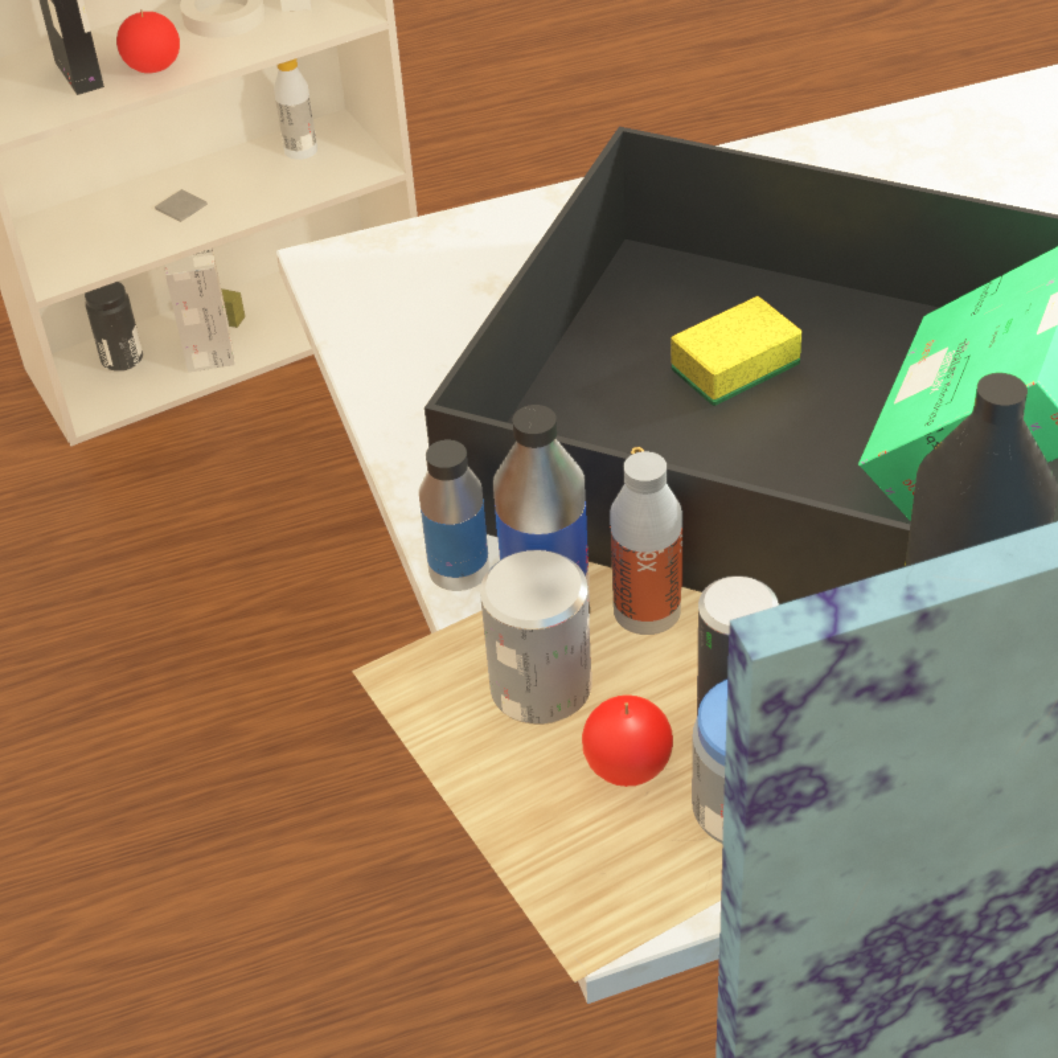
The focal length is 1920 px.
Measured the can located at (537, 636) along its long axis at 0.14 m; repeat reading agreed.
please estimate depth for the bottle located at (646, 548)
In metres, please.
Approximately 1.53 m

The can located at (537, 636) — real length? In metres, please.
0.14 m

